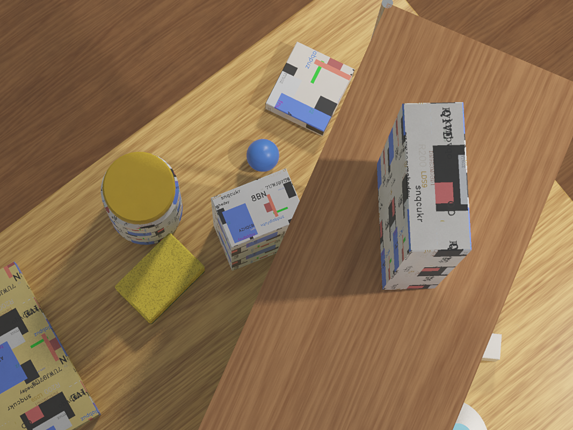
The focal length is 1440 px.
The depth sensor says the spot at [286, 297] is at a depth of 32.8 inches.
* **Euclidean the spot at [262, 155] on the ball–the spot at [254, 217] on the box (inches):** 5.3
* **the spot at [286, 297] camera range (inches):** 32.8
